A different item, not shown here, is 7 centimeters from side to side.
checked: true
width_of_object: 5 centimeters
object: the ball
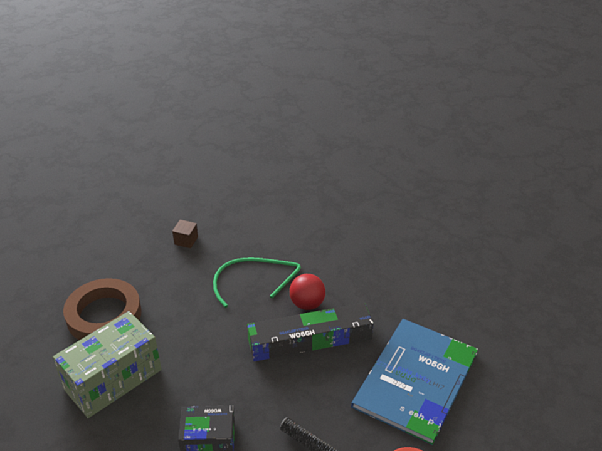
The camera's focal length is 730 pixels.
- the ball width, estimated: 5 centimeters.
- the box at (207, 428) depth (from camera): 88 centimeters.
